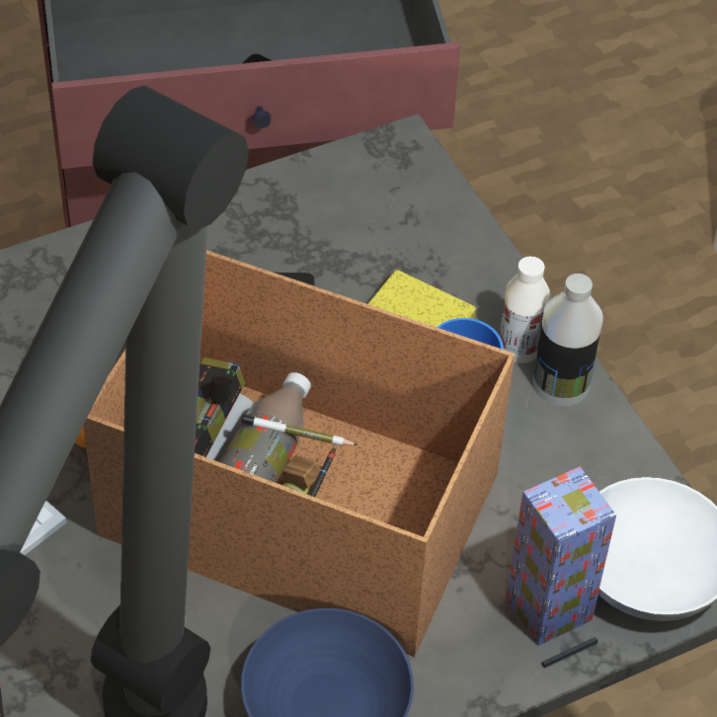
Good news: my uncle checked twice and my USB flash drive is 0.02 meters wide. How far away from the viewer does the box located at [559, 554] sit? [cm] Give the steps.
Physical size ≈ 9.6 cm
Endpoints: (513, 548), (605, 563)
Size in the image = √((605 - 513)² + (563 - 548)²) = 93 px
Focal length ≈ 1900 px
Distance = focal length · physical size / size in the image = 1900 · 9.6 / 93 = 196.1 cm
